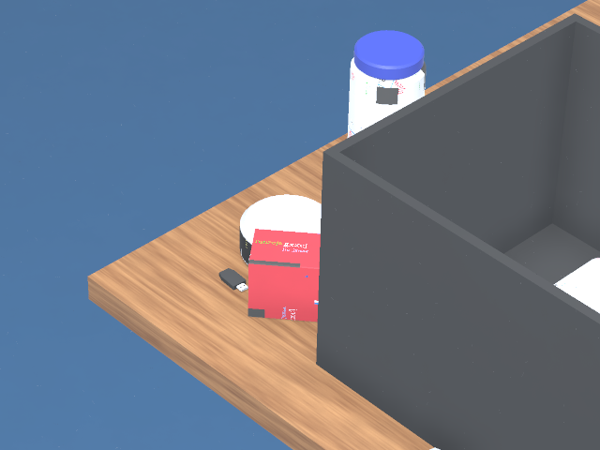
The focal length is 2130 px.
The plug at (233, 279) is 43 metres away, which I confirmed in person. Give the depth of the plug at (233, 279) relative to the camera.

About 1.87 metres, going by the photo. Is 43 metres a typo?

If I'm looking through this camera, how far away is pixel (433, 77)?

3.67 metres

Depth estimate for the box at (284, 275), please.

1.8 metres

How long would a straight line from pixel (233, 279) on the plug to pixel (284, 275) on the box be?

0.08 metres

